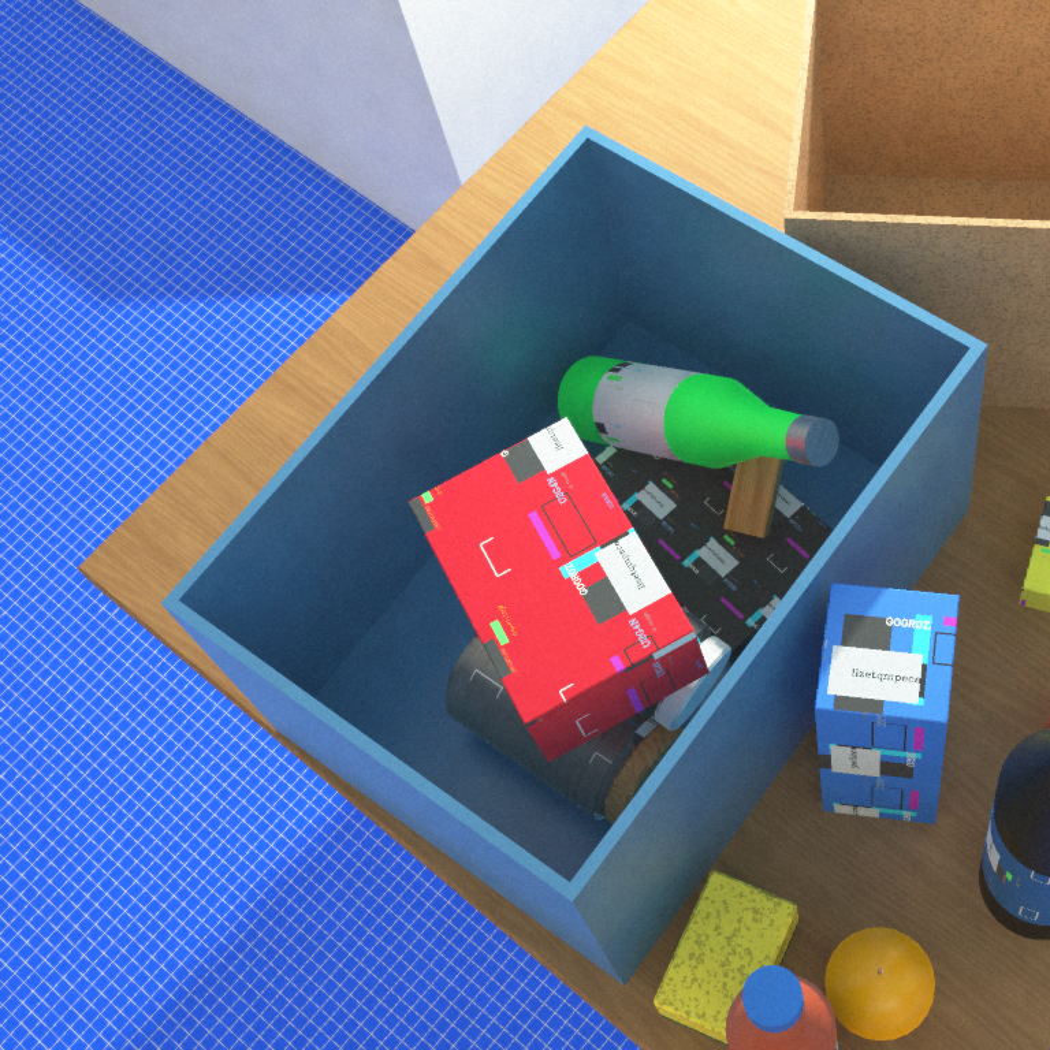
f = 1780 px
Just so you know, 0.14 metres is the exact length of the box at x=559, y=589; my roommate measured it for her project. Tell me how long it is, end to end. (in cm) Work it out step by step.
Real size: about 14.0 cm (as stated)
There's nothing to calculate: the length is 14.0 cm.
